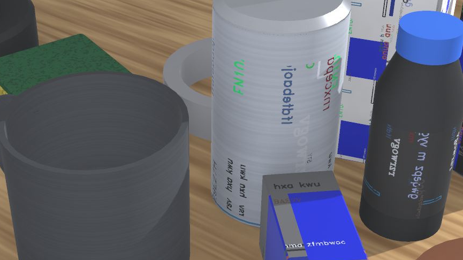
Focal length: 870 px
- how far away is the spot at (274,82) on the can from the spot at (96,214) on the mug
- 0.104m
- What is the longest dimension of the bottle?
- 0.119m
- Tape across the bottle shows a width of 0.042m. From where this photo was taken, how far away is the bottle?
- 0.411m
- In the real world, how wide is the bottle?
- 0.042m
